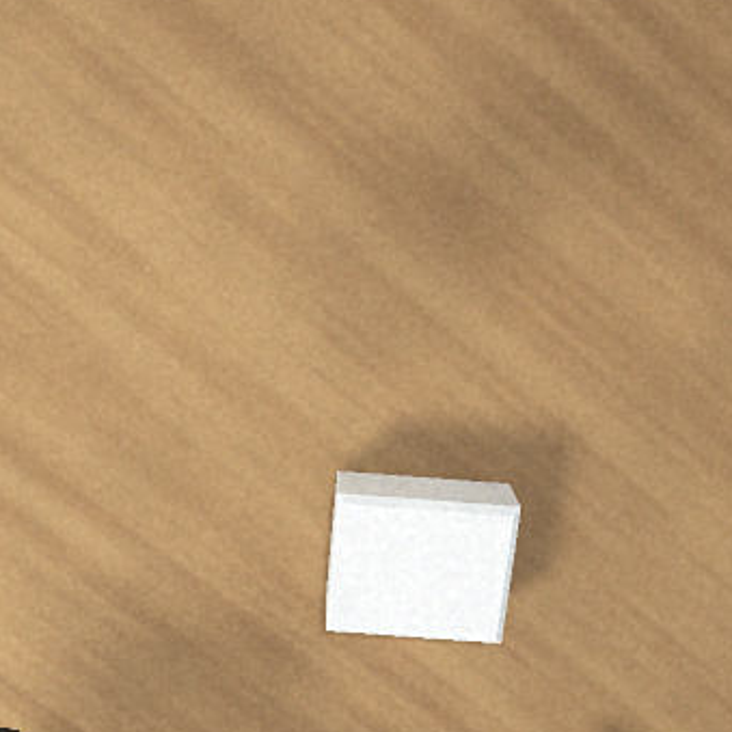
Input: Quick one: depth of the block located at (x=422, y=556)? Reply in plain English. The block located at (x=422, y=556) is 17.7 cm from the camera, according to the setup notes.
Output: It's 17.7 cm away.
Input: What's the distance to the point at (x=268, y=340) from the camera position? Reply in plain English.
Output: The depth is 18.2 cm.
